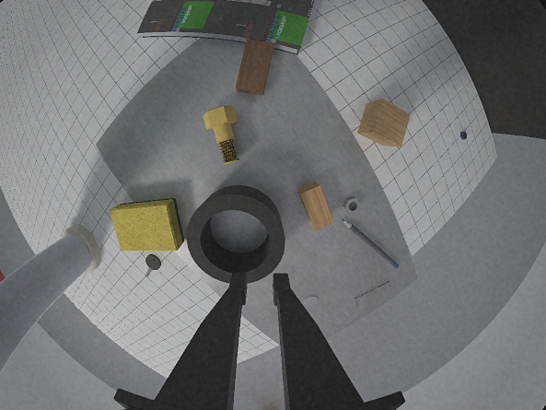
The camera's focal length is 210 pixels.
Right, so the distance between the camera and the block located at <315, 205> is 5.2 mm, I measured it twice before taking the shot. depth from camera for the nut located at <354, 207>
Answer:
262 mm.
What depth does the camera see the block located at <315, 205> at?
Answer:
That 5.2 mm doesn't fit this picture. I'd estimate 241 mm.
